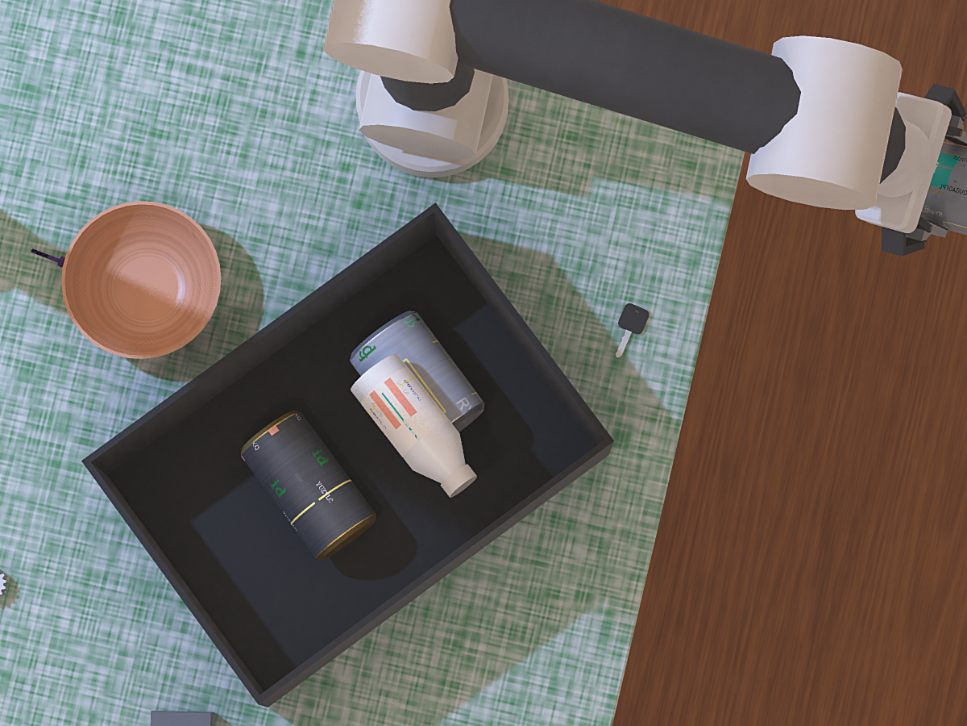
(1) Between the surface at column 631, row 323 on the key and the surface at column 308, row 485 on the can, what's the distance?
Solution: 0.33 m
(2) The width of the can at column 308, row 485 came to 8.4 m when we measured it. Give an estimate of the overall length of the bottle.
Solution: 0.13 m
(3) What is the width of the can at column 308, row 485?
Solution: 8.4 m can't be right. It looks like about 0.07 m.
